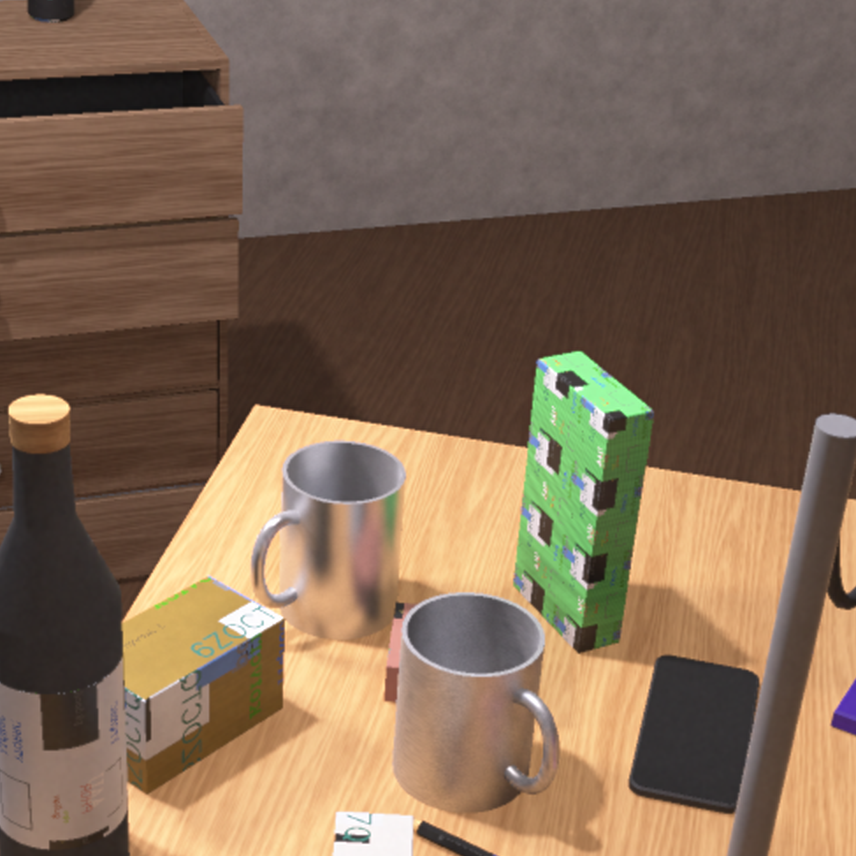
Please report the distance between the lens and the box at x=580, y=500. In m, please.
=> Around 1.229 meters.
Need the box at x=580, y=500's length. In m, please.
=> 0.197 meters.
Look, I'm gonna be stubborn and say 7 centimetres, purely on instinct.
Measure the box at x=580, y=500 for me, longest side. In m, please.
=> Probably 0.197 meters.
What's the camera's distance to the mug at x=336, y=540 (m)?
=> I'd estimate 1.23 meters.
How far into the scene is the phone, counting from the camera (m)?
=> Estimated at 1.197 meters.
